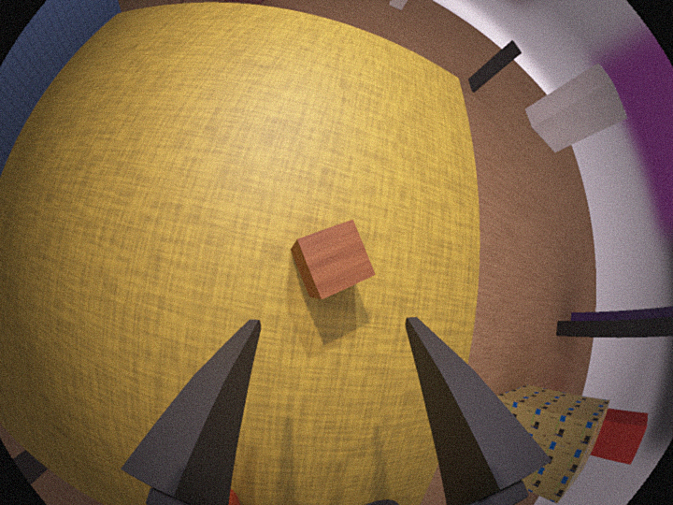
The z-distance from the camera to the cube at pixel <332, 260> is 171 millimeters.
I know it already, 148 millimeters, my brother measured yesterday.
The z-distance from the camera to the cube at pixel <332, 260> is 148 millimeters.
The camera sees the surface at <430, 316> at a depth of 210 millimeters.
